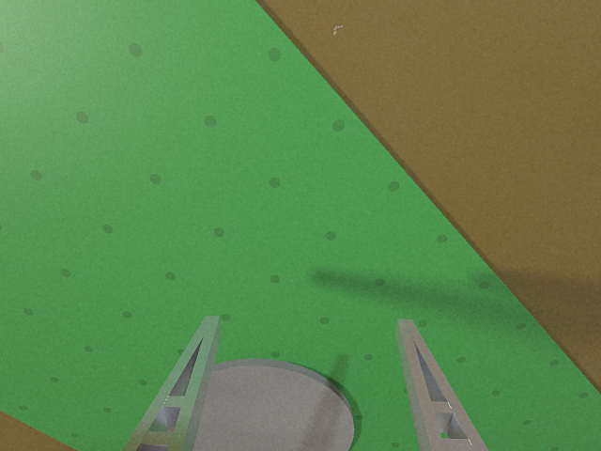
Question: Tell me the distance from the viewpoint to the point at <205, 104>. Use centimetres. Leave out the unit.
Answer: 12.4

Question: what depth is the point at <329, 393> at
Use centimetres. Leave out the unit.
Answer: 17.9

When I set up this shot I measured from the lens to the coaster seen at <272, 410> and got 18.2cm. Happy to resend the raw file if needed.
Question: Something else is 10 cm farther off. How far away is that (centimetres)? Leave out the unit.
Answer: 28.2

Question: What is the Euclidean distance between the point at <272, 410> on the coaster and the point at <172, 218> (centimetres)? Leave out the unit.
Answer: 9.8

